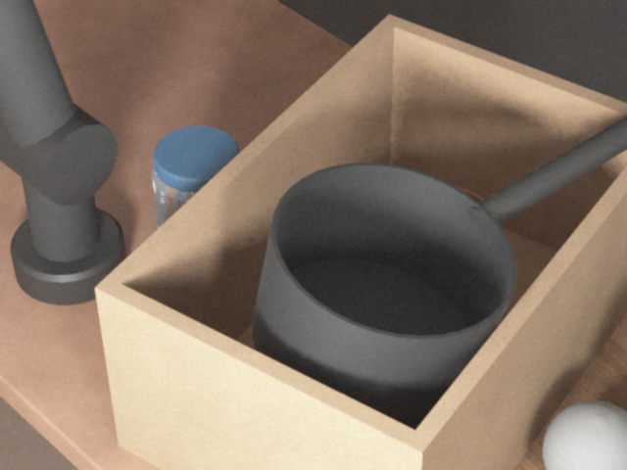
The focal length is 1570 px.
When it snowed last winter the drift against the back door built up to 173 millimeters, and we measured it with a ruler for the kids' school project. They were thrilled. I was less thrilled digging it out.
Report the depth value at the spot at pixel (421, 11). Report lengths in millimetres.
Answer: I'd say 1741 millimeters.
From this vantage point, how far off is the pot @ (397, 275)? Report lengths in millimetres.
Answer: The pot @ (397, 275) sits about 1175 millimeters away.
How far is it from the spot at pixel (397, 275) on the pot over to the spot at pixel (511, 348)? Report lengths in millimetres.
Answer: approx 155 millimeters
